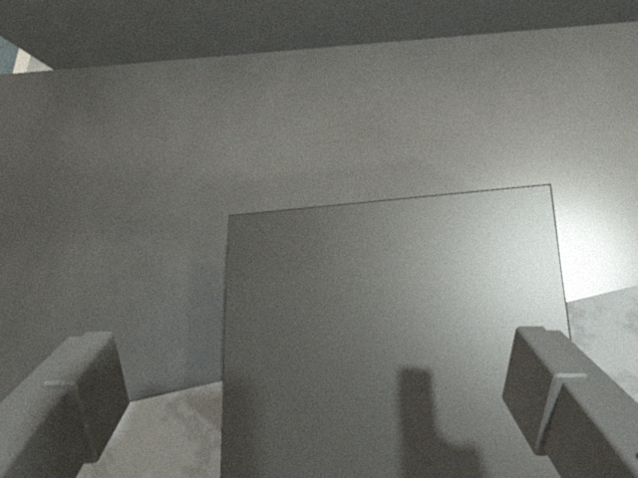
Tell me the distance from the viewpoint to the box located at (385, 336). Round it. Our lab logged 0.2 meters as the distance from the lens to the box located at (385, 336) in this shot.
0.2 meters.
